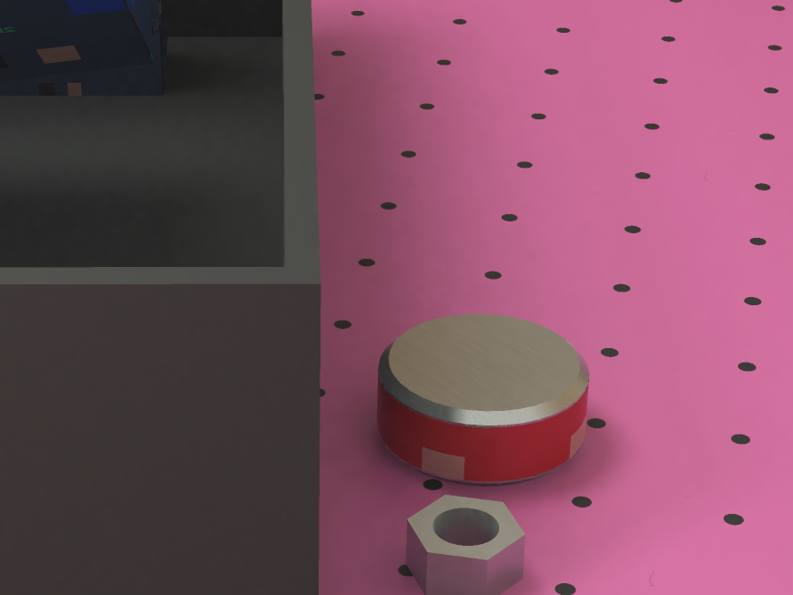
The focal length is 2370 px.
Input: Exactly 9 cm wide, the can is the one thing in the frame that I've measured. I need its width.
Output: 9 cm.
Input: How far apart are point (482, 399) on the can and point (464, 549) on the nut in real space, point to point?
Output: 9 cm.
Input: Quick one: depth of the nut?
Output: 94 cm.
